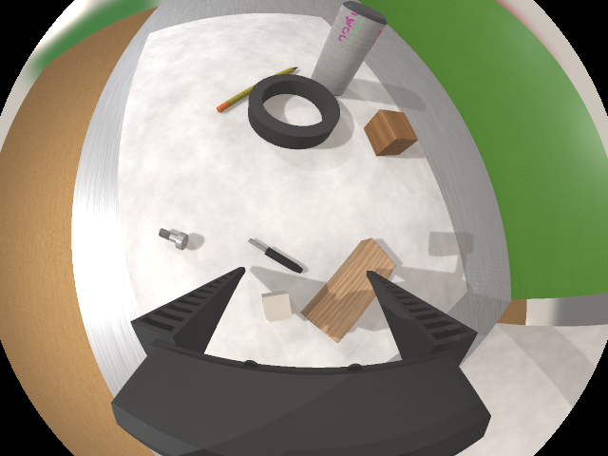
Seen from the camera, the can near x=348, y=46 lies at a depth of 15.2 cm.
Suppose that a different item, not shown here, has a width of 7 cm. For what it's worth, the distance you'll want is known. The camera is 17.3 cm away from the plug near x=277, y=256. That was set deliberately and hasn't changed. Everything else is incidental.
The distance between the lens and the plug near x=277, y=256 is 17.3 cm.
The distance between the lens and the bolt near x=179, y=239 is 14.7 cm.
